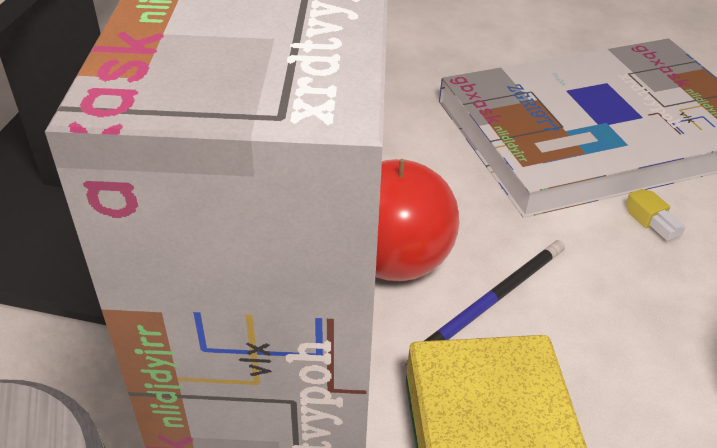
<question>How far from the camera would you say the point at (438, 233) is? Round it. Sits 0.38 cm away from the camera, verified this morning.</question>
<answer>It looks closer to 0.38 m, so I'd double-check that 0.38 cm.</answer>
